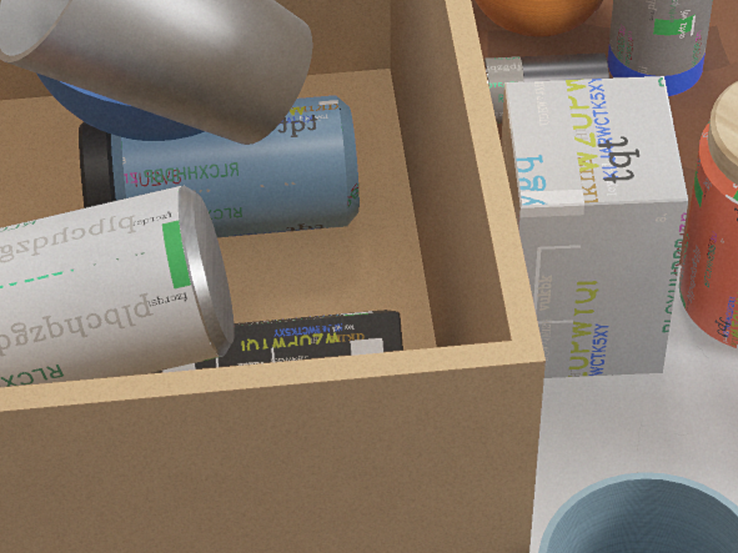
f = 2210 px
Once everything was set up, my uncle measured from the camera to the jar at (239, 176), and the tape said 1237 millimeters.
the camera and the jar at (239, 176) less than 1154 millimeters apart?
No
